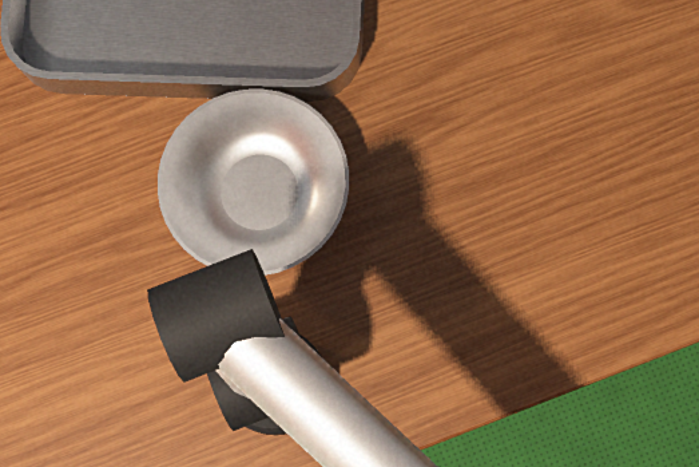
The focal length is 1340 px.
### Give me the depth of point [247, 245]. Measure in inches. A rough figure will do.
approx. 43 inches

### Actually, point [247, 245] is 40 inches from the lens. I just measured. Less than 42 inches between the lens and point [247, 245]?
yes

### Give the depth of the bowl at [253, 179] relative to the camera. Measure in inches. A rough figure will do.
approx. 41 inches

